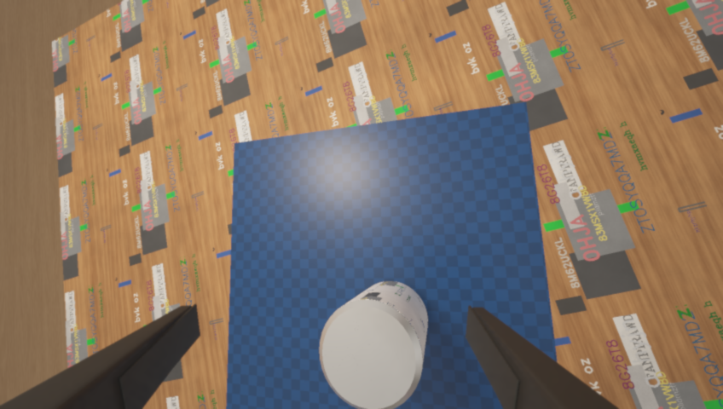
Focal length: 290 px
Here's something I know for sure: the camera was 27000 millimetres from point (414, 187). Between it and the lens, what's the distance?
I think there's been a mix-up: it looks like 313 millimetres, not 27000 millimetres.
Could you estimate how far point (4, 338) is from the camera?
~1370 millimetres
